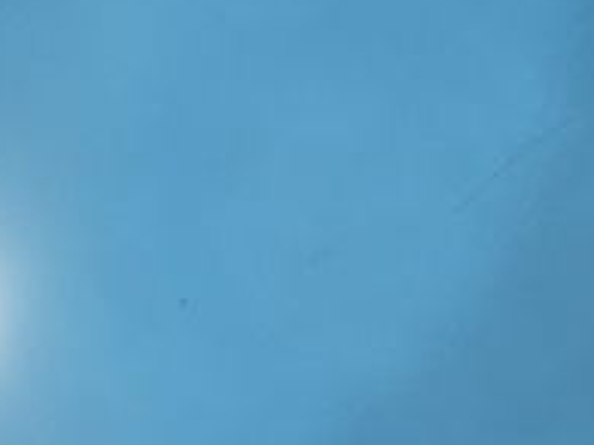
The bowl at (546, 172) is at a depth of 16.1 cm.
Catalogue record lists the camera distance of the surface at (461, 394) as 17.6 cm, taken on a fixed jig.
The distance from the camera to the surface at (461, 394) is 17.6 cm.
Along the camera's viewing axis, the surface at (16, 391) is 16.7 cm out.
